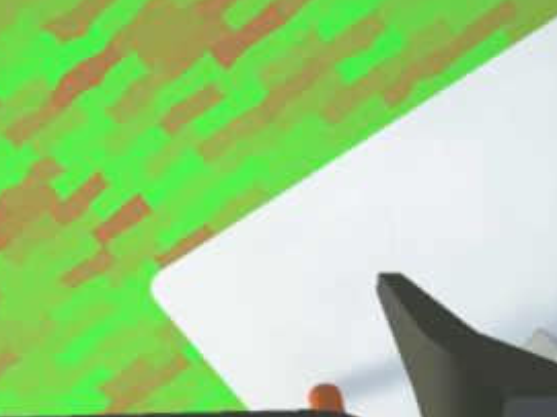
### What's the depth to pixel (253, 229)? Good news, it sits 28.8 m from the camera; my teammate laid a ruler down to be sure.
Roughly 28.8 cm. The 28.8 m figure must have the wrong number or unit.

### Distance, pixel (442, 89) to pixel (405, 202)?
5.7 cm

